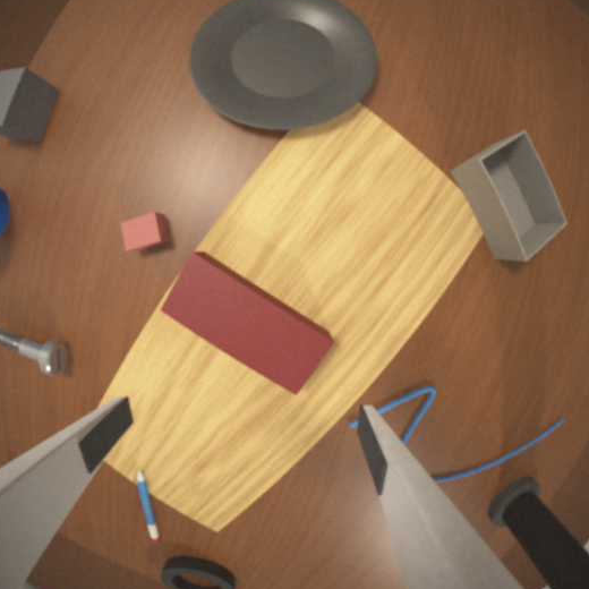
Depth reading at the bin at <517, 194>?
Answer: 26.4 centimeters
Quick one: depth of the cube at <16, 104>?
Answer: 18.6 centimeters
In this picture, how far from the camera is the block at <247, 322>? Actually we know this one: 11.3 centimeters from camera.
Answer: 11.3 centimeters
